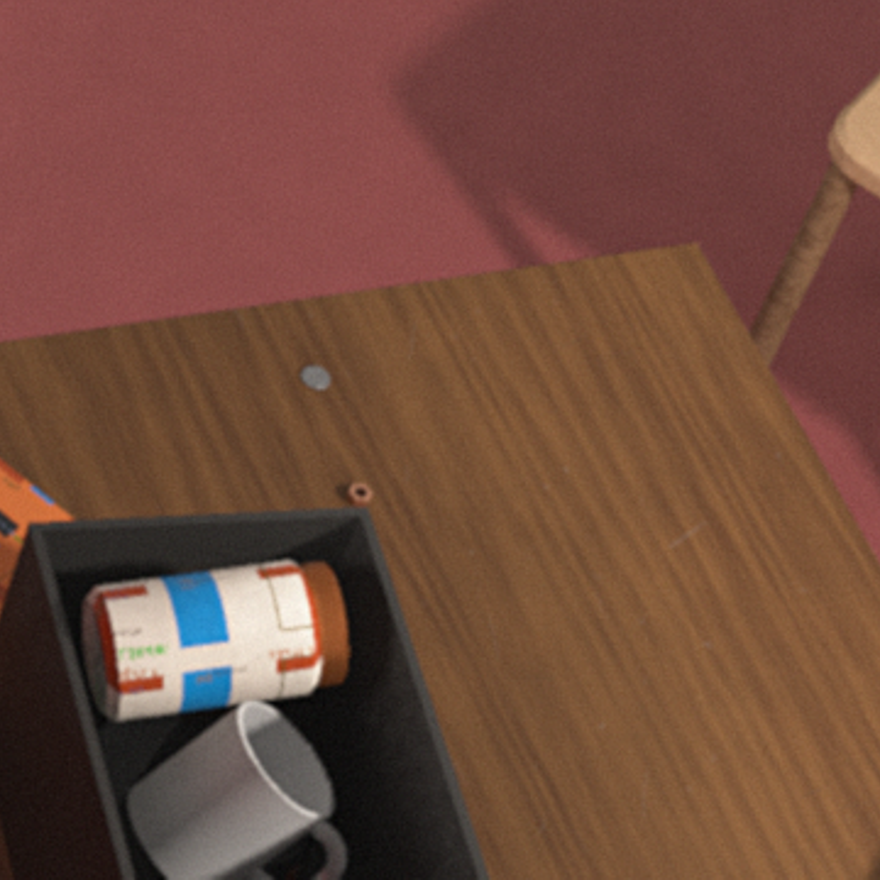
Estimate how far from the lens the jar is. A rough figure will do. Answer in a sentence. That's 237 centimeters.
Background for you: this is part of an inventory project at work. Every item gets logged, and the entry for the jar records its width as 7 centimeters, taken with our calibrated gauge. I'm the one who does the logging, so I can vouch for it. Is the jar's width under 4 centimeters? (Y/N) N
